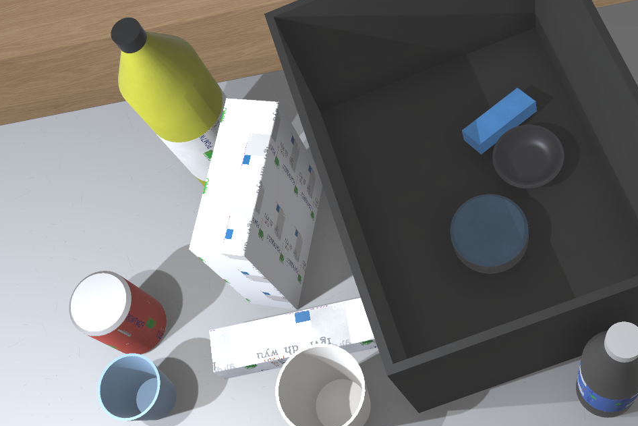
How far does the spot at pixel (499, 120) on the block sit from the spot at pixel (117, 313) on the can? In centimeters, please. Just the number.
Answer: 48.2
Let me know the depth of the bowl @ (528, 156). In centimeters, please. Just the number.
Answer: 103.2
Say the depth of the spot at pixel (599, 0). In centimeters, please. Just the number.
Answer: 209.4
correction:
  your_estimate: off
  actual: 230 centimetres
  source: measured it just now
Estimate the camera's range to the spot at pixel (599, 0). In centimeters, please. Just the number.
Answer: 230
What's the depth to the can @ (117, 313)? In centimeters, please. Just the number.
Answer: 106.1
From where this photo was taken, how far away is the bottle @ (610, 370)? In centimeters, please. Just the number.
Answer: 84.4
